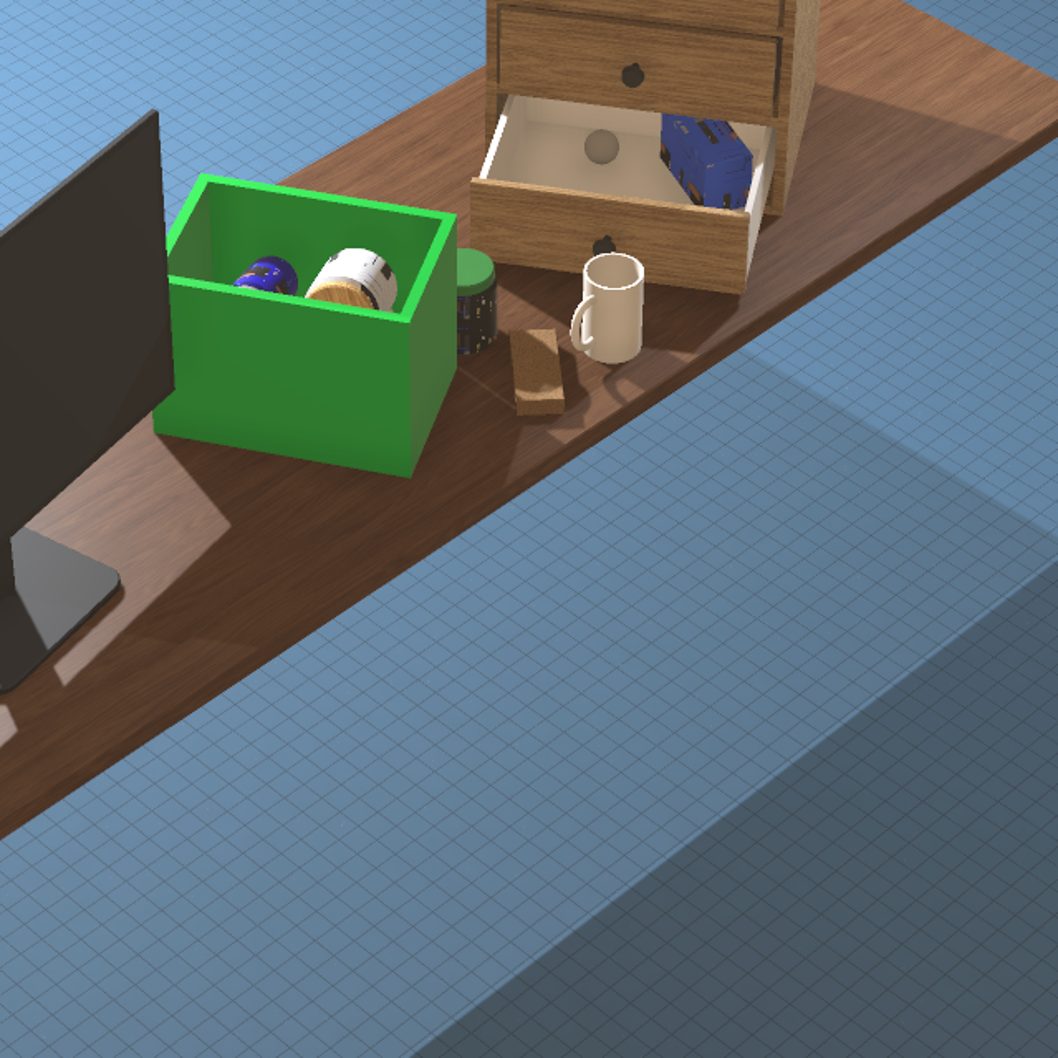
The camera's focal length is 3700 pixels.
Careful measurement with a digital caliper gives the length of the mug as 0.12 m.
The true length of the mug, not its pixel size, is 0.12 m.
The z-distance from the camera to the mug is 4.08 m.
